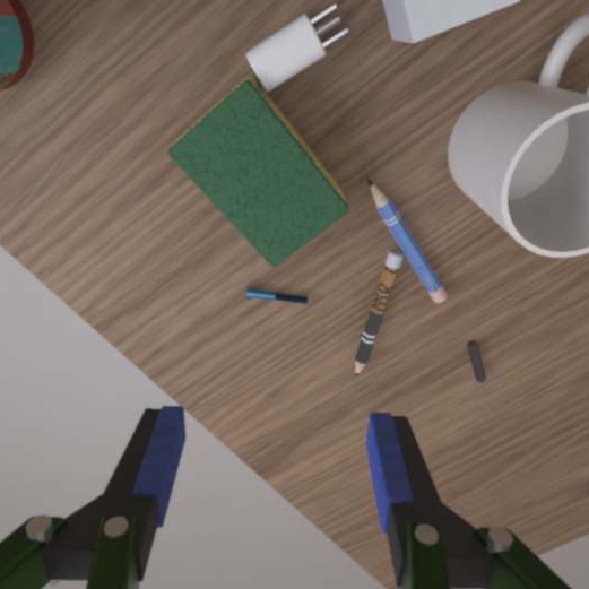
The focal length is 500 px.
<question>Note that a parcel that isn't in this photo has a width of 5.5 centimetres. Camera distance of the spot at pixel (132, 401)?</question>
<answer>124.1 centimetres</answer>
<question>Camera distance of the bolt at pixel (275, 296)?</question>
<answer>35.2 centimetres</answer>
